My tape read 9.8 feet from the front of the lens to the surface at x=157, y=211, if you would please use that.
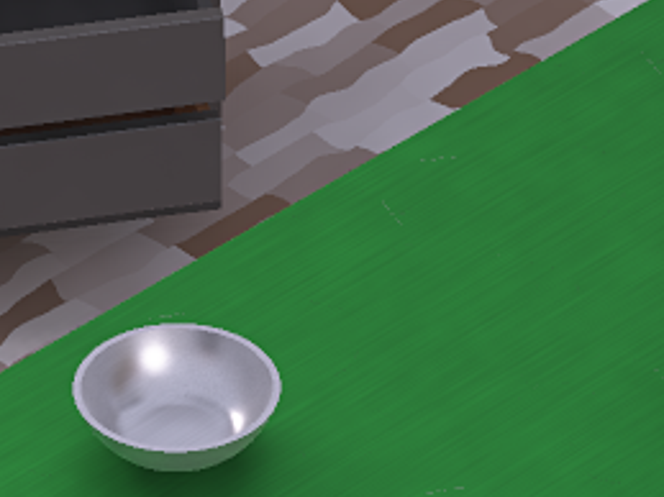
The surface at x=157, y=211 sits 9.8 feet from the camera.
